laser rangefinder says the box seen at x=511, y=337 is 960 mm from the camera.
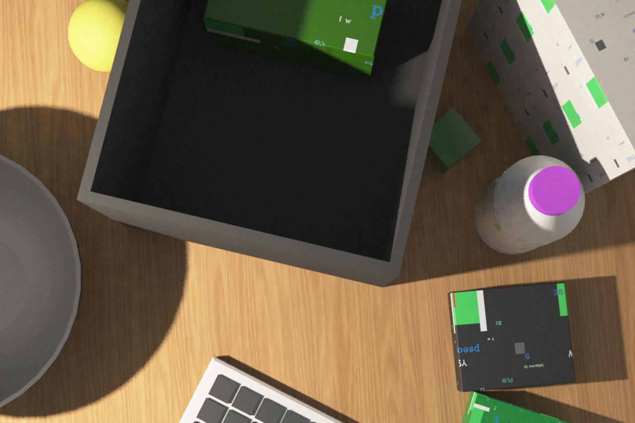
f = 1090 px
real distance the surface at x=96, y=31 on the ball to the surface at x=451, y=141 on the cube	327 mm
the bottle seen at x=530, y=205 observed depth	844 mm
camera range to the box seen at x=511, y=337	960 mm
